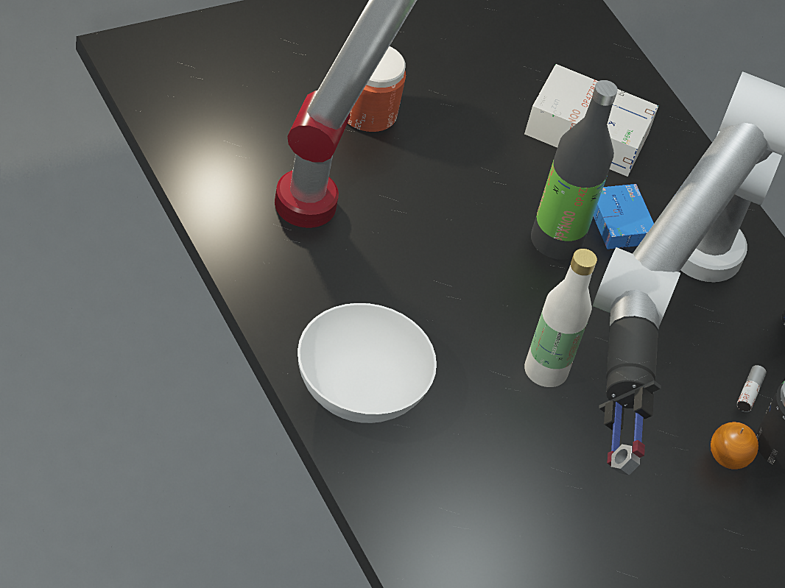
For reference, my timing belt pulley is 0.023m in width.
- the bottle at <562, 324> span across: 0.06m
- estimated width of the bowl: 0.18m
